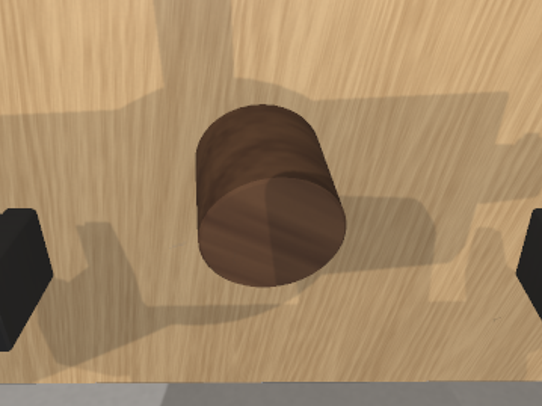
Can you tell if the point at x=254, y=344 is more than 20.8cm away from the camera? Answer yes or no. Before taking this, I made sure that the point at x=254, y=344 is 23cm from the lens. yes
